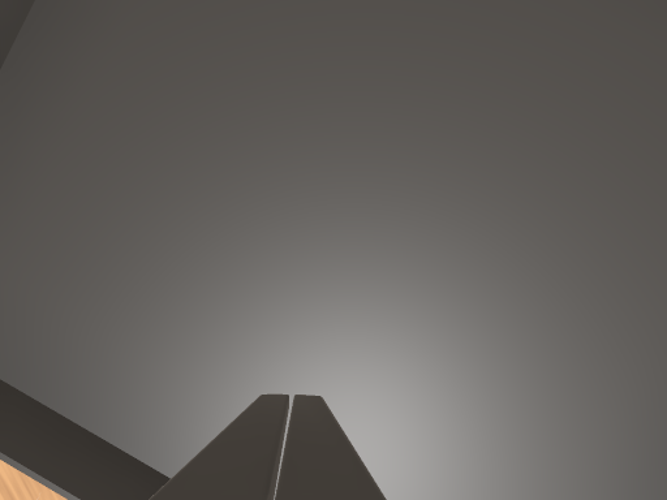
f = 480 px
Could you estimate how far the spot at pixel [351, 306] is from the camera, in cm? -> 18.5 centimetres.
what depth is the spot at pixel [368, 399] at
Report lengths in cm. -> 18.4 centimetres.
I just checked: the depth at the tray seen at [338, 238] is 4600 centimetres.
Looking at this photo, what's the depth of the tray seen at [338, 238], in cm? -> It looks closer to 18.5 centimetres, so I'd double-check that 4600 centimetres.
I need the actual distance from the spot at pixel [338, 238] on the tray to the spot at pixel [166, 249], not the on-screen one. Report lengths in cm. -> 6.8 centimetres.
